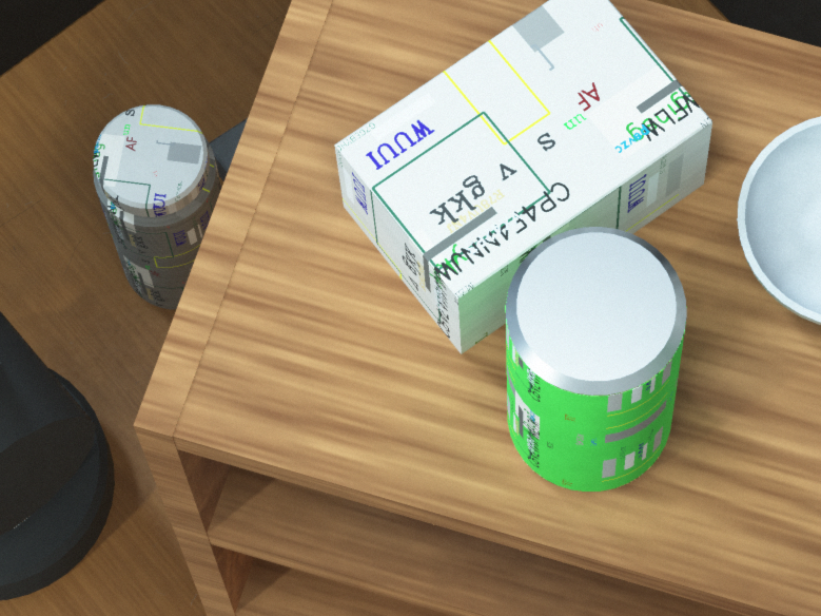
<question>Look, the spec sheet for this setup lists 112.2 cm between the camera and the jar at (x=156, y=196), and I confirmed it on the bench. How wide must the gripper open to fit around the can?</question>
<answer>About 4.9 cm</answer>
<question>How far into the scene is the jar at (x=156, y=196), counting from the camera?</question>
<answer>112.2 cm</answer>
